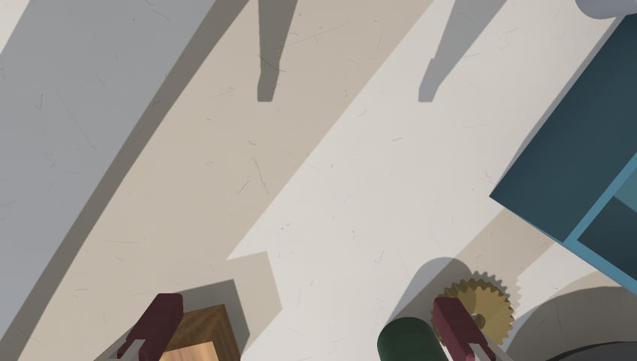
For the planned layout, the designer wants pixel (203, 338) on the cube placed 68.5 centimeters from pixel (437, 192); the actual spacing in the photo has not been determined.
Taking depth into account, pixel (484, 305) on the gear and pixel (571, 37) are 14.1 centimeters apart.
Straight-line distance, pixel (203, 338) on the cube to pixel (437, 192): 13.6 centimeters.
